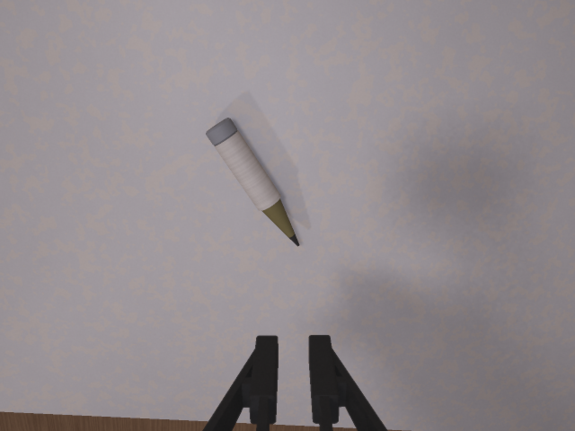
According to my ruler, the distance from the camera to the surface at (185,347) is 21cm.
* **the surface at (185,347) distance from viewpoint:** 21cm
